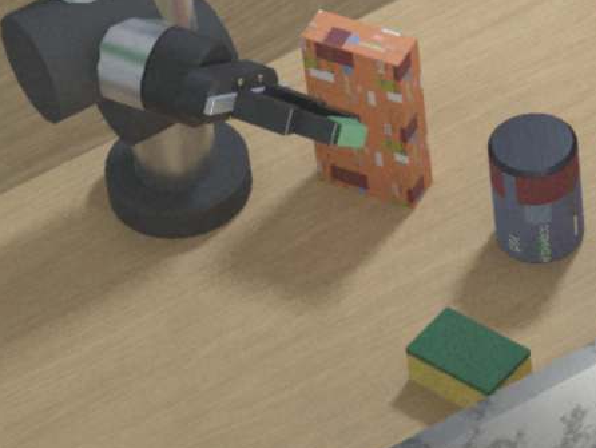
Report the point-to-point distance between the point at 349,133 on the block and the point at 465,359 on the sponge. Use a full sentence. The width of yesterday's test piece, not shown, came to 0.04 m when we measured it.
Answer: A string stretched from the point at 349,133 on the block to the point at 465,359 on the sponge would measure 0.3 m.
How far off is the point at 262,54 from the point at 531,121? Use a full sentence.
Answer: Measured point to point, the point at 531,121 and the point at 262,54 are 1.6 m apart.
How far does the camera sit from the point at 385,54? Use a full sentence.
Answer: The camera is separated from the point at 385,54 by 4.21 m.
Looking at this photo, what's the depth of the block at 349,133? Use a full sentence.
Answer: The z-distance from the camera to the block at 349,133 is 3.93 m.
